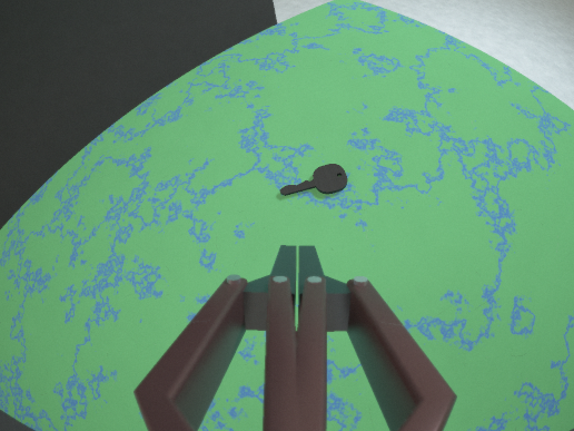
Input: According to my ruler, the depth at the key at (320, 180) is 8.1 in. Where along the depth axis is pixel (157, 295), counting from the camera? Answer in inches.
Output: About 7.3 in.
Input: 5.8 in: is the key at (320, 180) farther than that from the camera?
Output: Yep.
